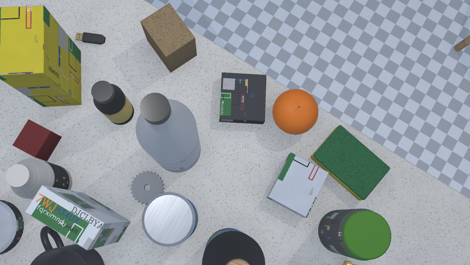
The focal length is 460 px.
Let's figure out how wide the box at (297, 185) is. 2.8 inches
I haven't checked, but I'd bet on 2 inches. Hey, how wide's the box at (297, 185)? 2.8 inches
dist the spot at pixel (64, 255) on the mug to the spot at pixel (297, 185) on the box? 15 inches
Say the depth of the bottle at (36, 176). 24.6 inches
